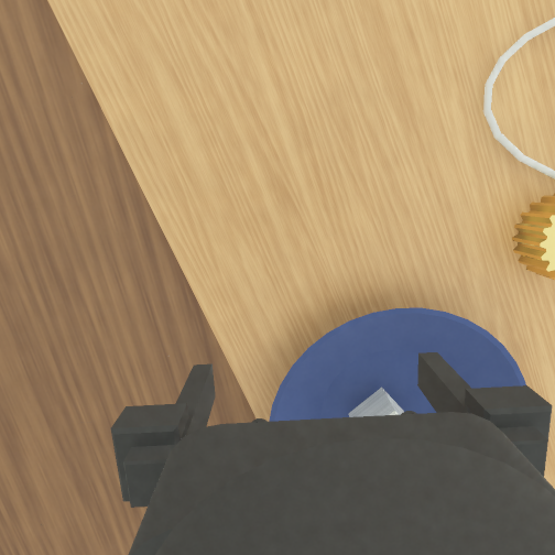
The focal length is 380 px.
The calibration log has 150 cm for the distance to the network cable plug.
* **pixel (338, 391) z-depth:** 22.7 cm.
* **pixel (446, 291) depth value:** 21.8 cm.
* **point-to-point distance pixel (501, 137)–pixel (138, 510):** 31.2 cm.
